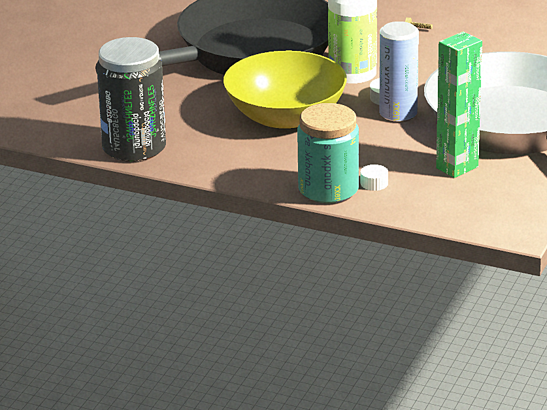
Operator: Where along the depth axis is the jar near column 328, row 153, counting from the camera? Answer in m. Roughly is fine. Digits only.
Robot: 2.8
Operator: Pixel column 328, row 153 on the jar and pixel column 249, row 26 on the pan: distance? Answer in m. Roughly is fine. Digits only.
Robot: 0.5
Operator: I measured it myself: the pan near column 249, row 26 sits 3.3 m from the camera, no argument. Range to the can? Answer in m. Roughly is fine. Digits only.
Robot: 3
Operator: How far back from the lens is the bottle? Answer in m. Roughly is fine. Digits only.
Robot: 3.1
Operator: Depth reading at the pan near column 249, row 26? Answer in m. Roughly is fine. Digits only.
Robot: 3.3
